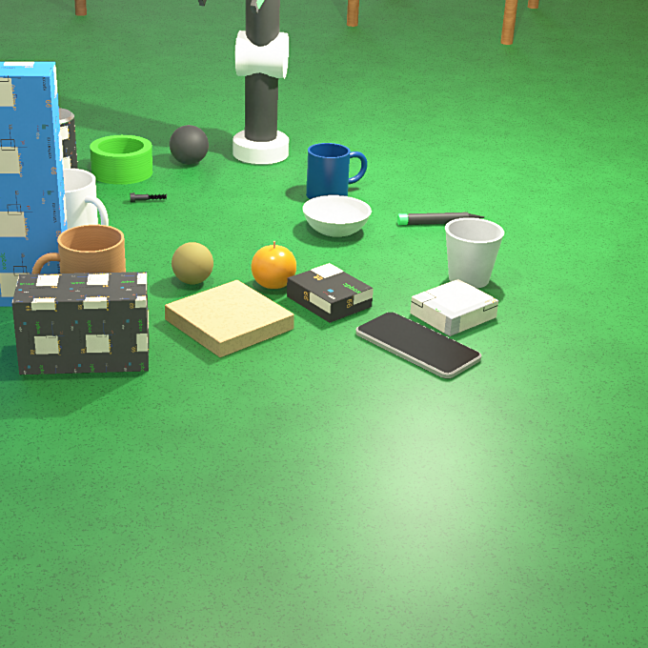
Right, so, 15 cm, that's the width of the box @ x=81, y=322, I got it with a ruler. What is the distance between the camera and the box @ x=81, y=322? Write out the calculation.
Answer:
True size ~ 15.0 cm (given)
Opposite edges: (15, 324), (148, 321)
Apparent size = sqrt((148 - 15)**2 + (324 - 321)**2) = 133 px
Focal length ~ 1120 px
Distance from the camera = focal length * true size / apparent size = 1120 * 15.0 / 133 = 126.3 cm
